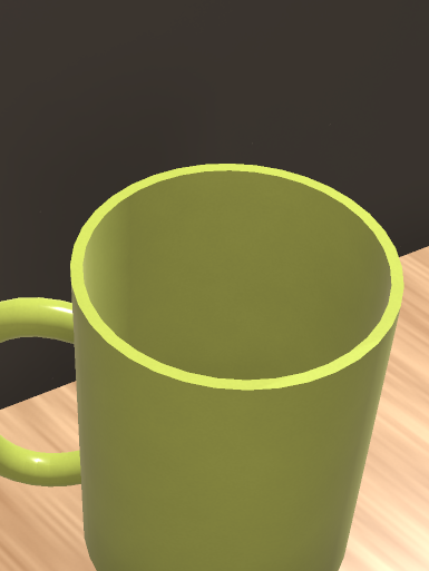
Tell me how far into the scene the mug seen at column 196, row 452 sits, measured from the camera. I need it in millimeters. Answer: The range from the camera to the mug seen at column 196, row 452 is 278mm.
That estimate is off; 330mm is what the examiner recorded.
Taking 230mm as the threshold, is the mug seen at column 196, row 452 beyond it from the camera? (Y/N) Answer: Y
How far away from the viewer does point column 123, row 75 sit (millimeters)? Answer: The distance between the lens and point column 123, row 75 is 391mm.
